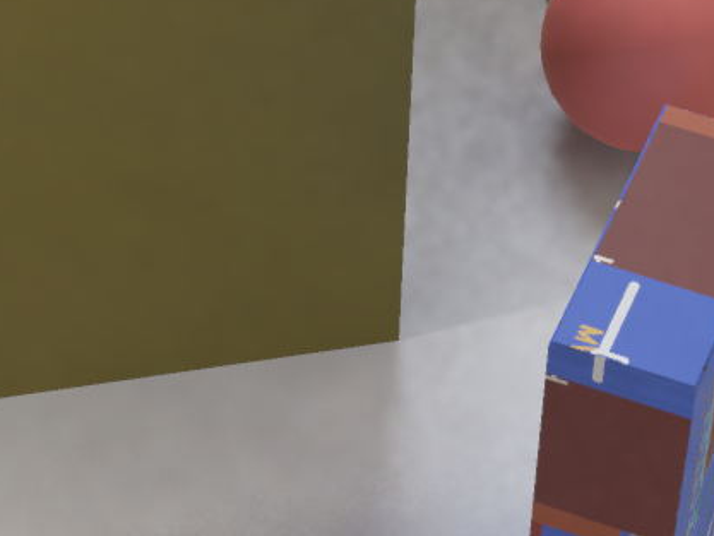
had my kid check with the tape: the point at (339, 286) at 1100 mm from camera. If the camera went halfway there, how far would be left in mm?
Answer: 550
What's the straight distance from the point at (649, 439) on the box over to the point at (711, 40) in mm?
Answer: 261
